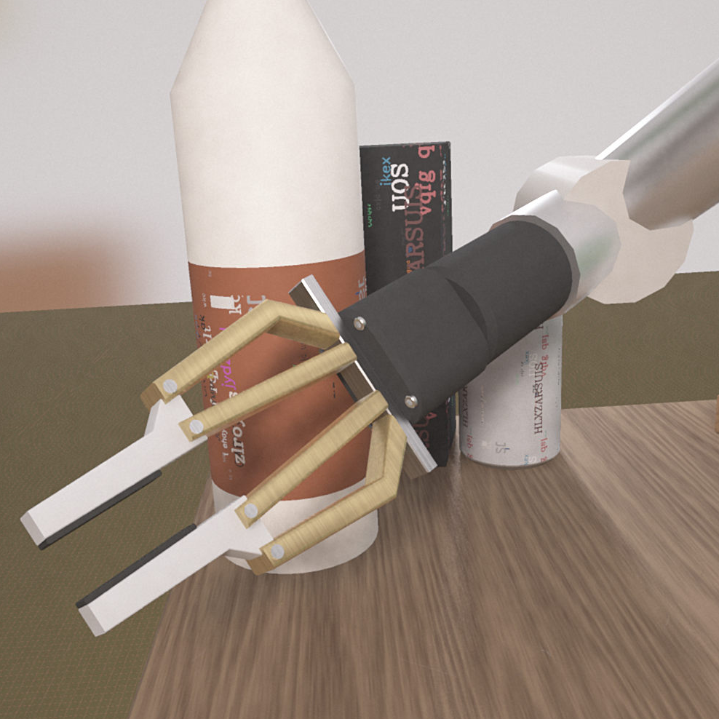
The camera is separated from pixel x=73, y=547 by 198.7 centimetres.
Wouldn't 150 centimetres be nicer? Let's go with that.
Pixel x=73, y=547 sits 198.7 centimetres from the camera.
